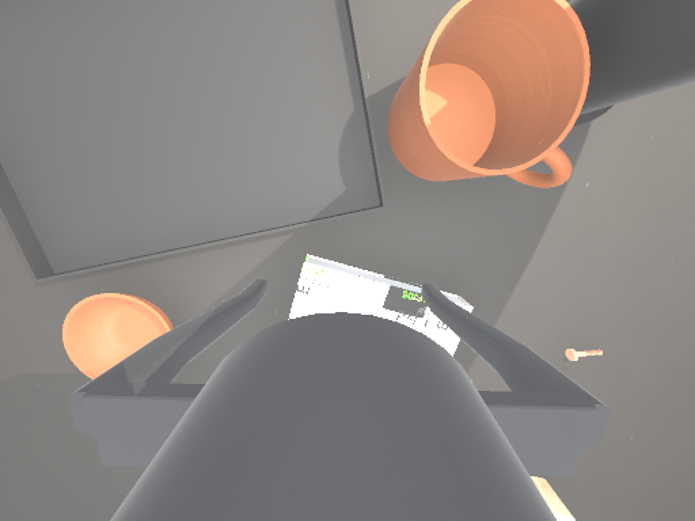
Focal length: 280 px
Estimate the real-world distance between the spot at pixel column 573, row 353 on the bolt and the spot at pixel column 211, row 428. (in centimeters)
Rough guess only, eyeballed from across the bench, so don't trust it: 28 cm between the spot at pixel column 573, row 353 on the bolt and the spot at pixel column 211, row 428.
34.9 centimeters
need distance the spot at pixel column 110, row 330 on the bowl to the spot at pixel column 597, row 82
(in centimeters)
41.7 centimeters
